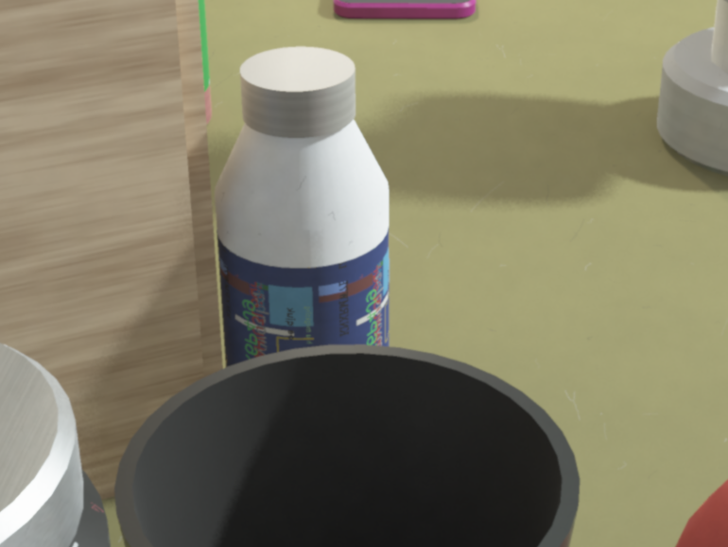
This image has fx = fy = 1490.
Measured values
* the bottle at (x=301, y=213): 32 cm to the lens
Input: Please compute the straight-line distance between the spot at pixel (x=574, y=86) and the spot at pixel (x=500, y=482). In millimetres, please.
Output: 341 millimetres.
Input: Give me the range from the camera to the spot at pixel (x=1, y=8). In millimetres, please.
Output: 283 millimetres.
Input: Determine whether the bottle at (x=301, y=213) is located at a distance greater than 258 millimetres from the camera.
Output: Yes.
